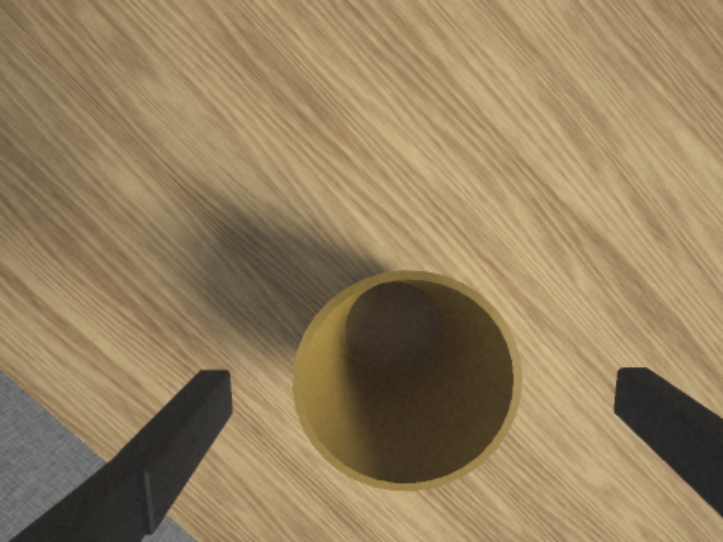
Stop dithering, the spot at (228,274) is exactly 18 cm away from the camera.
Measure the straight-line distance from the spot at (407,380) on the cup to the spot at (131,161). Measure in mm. Approx. 138 mm
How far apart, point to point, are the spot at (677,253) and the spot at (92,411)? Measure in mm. Approx. 250 mm
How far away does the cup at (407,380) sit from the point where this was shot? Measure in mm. Approx. 178 mm
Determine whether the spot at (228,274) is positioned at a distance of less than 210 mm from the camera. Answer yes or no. Yes
